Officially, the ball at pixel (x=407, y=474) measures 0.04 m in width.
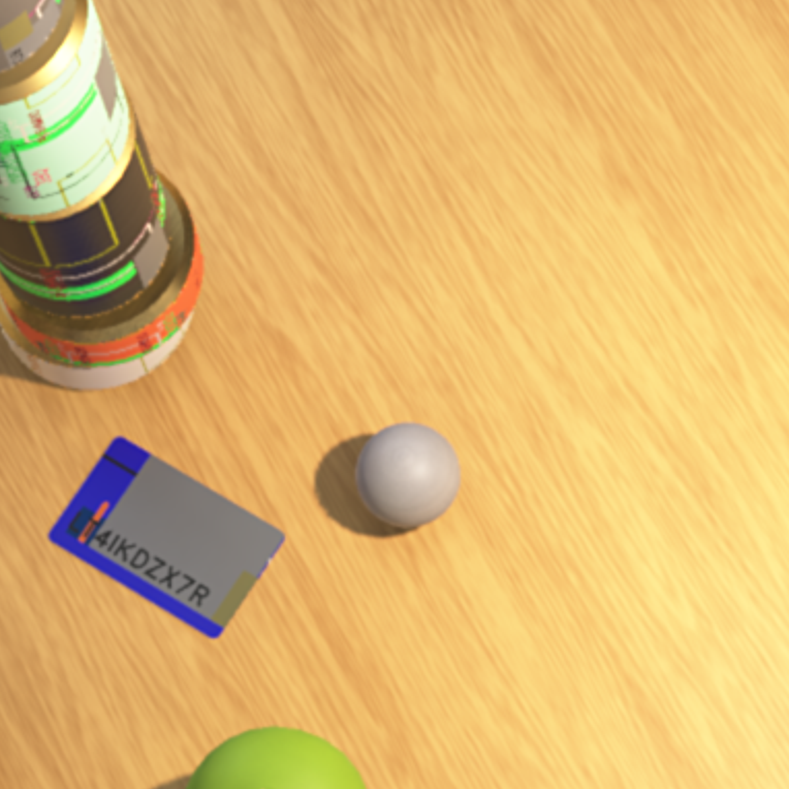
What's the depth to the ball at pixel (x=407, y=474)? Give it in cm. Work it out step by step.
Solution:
Actual size ≈ 4.0 cm, as given
Opposite edges: (356, 475), (459, 475)
Size in pixels = 459 - 356 = 103 px
Focal length ≈ 4280 px
Depth = focal length × actual size / size in pixels = 4280 × 4.0 / 103 = 166.2 cm
